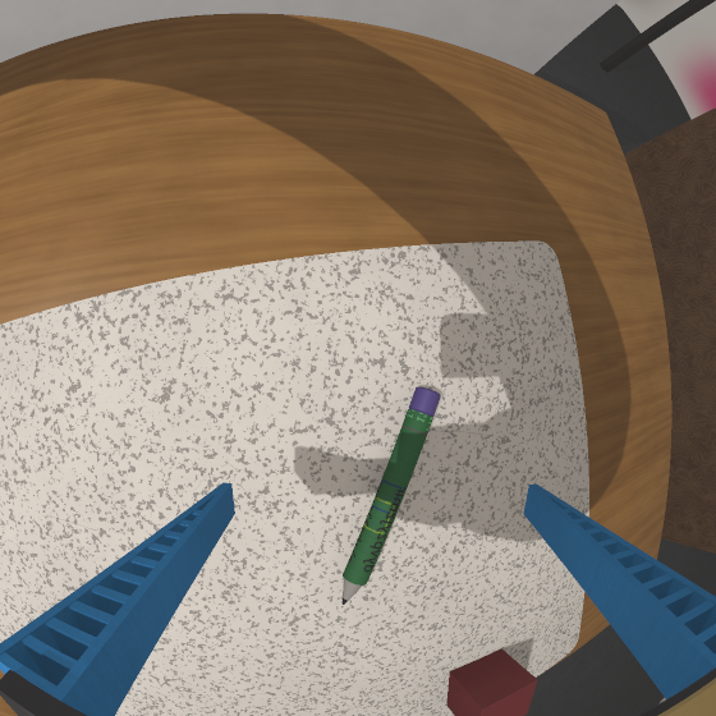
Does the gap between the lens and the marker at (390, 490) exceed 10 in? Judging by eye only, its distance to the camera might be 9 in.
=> nope
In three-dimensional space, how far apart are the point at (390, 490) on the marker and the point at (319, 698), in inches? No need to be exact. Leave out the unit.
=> 7
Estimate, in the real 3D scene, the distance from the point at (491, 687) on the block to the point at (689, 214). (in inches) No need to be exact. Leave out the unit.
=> 24
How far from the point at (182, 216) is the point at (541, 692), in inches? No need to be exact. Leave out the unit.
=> 86
